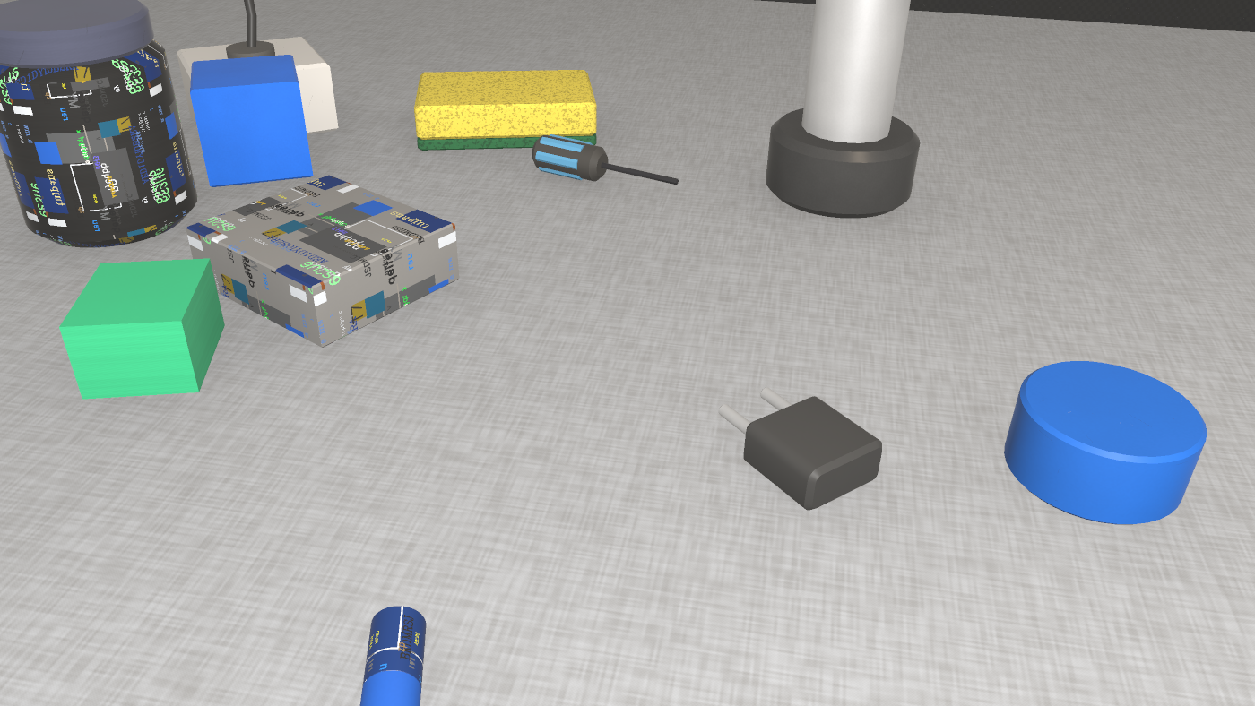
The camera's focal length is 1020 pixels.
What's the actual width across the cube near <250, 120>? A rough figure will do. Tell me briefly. Just about 5 centimetres.
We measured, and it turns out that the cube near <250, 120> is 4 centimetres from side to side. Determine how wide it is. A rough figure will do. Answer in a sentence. You said it's 4 centimetres.
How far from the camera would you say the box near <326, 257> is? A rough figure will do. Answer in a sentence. The camera is 31 centimetres from the box near <326, 257>.
